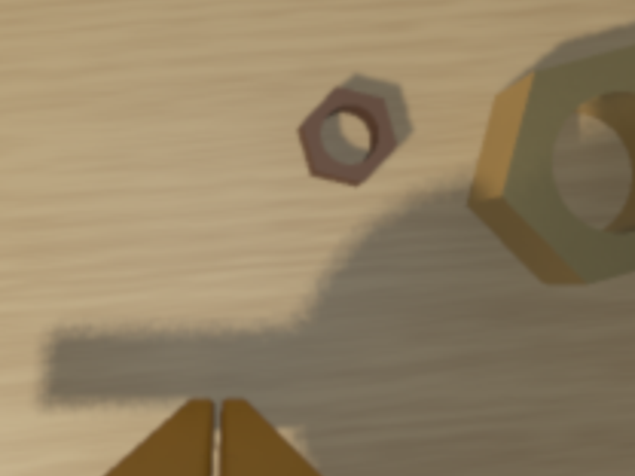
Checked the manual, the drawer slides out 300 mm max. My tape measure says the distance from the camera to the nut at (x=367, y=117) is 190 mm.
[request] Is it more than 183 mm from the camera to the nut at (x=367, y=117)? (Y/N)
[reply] Y
